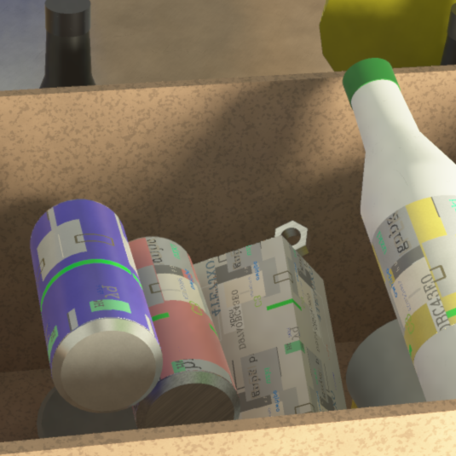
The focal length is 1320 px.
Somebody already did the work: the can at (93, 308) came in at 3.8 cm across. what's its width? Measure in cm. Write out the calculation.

Real size ≈ 3.8 cm (your figure)
Answer: 3.8 cm
